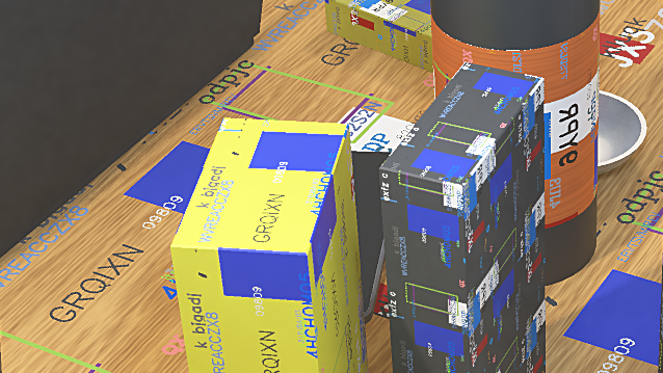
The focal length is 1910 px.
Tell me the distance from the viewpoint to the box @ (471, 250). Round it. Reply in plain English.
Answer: 84 cm or so.
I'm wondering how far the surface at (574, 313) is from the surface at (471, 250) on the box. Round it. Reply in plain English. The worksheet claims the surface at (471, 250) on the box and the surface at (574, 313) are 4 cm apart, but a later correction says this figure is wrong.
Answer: Around 21 cm, point to point.
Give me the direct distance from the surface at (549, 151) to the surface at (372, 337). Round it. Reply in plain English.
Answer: 14 cm
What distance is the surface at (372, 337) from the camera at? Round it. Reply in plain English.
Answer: Its depth is about 103 cm.
